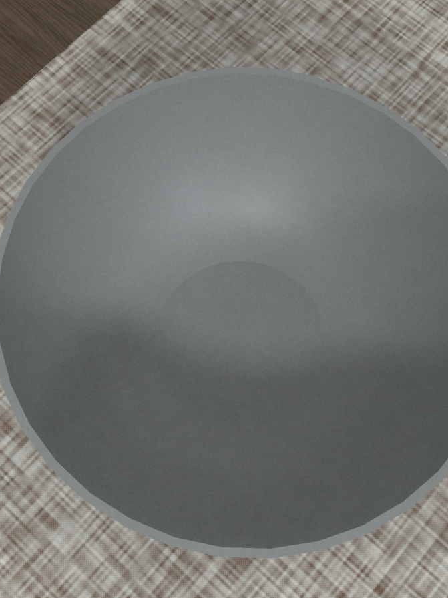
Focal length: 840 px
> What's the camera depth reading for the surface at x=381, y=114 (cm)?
32.9cm.
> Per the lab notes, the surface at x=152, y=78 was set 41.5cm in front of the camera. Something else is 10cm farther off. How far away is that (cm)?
51.5cm.
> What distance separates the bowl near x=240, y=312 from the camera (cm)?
37.2cm.
